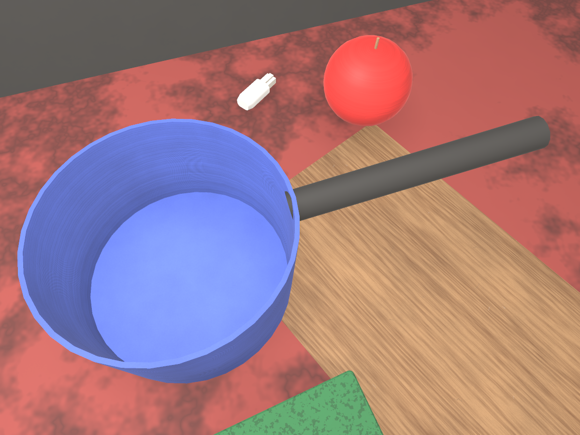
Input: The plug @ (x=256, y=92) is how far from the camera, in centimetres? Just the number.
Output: 41.5
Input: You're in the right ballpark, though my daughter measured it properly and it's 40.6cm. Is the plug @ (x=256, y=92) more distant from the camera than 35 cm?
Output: Yes
